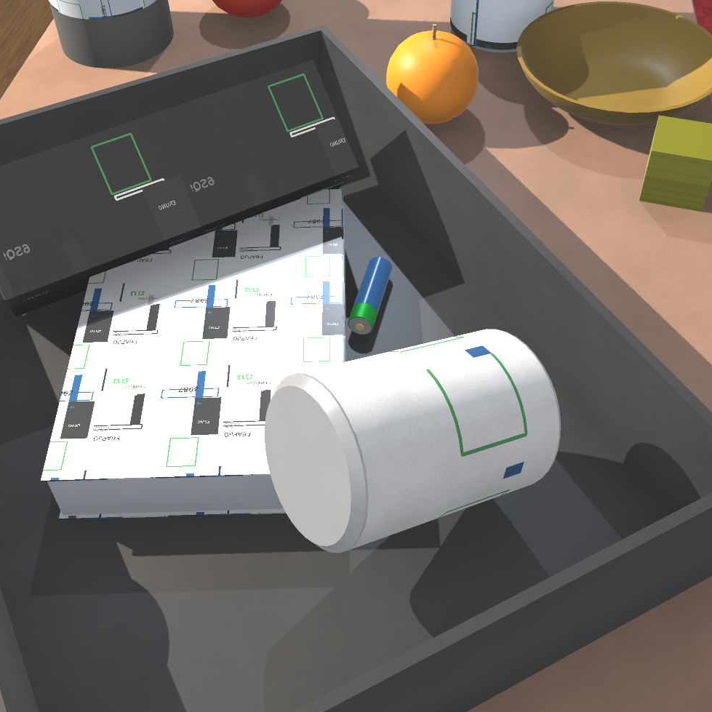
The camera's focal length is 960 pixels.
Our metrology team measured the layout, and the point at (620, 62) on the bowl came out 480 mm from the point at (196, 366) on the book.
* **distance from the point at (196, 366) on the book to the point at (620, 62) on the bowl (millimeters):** 480
